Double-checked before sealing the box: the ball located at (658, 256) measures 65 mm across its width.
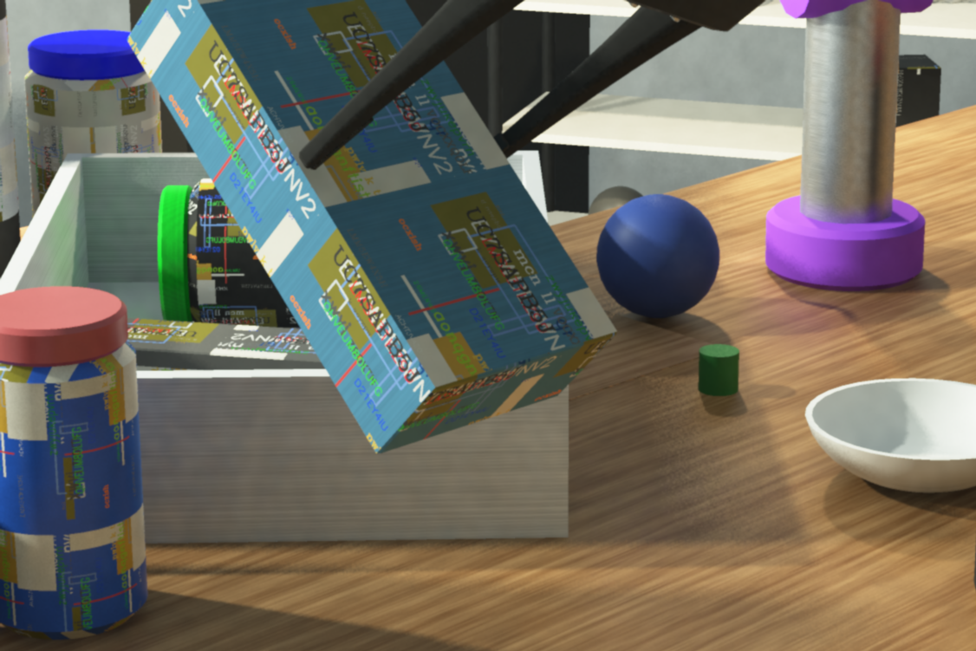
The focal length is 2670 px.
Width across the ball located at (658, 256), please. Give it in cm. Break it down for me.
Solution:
Physical size = 6.5 cm (as stated)
No estimate is needed, so the answer is 6.5 cm.
